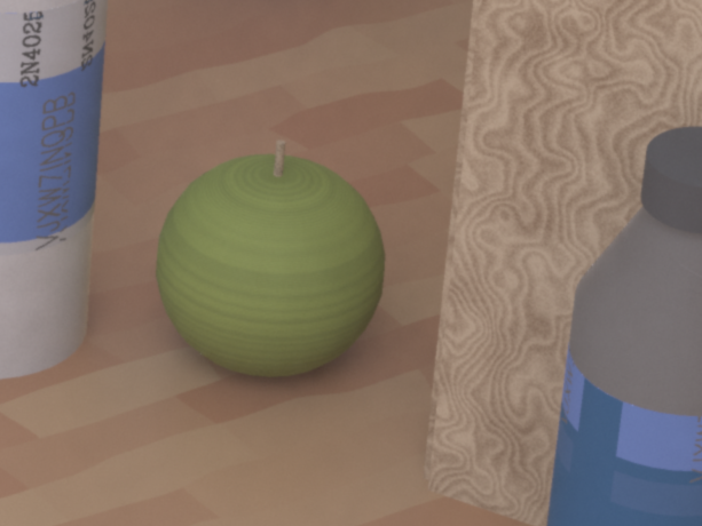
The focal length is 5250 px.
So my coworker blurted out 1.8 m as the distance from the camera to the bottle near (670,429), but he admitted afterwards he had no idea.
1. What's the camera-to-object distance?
The distance from the camera to the bottle near (670,429) is 1.3 m.
